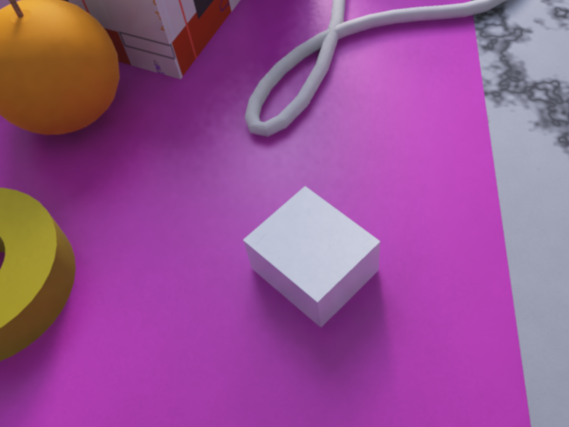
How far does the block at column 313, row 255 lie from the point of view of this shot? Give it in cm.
Approximately 22.5 cm

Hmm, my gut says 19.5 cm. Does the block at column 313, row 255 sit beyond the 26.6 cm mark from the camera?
No

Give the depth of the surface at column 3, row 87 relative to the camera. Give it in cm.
Approximately 26.3 cm

